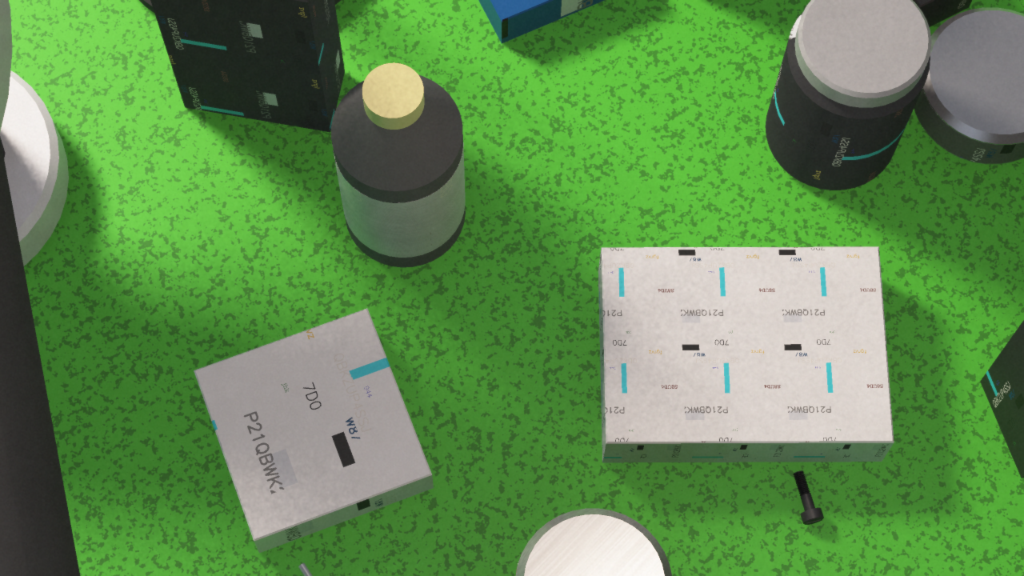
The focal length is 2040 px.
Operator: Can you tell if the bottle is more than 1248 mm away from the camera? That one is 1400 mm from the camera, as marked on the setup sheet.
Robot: Yes
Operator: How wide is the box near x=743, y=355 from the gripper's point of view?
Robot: 207 mm
